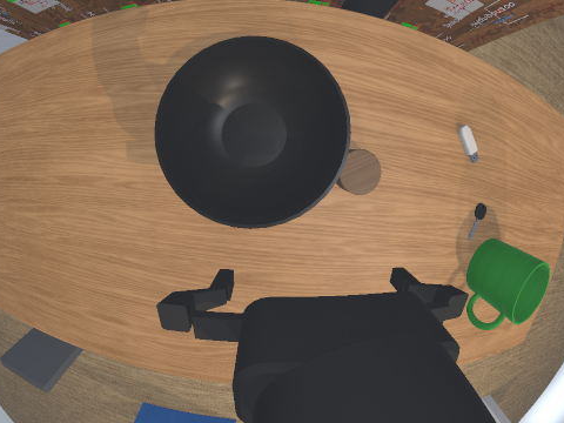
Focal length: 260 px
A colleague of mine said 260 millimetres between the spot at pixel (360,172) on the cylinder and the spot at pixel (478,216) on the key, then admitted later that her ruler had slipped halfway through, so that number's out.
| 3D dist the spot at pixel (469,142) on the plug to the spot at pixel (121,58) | 418 millimetres |
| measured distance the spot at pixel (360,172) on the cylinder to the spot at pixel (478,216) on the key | 203 millimetres |
